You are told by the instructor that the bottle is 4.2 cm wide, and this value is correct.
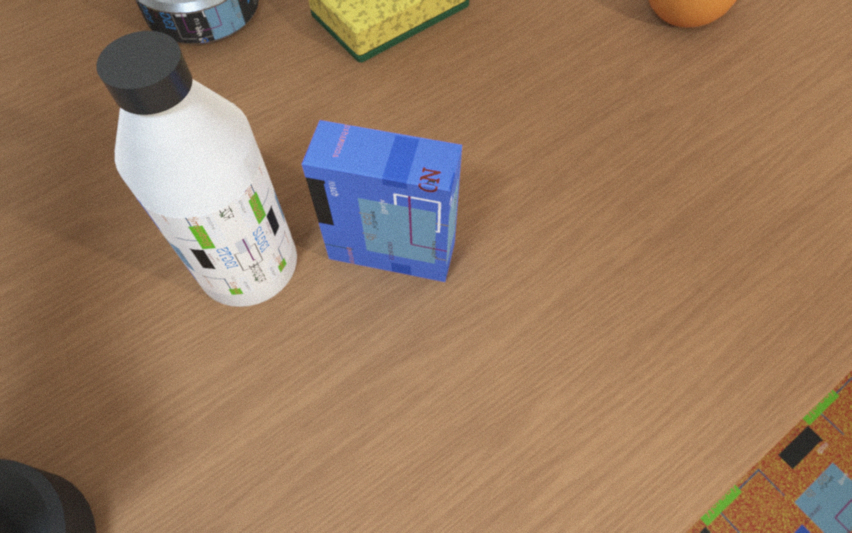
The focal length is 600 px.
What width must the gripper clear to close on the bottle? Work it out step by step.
Actual size = 4.2 cm, as given
So the width is 4.2 cm.
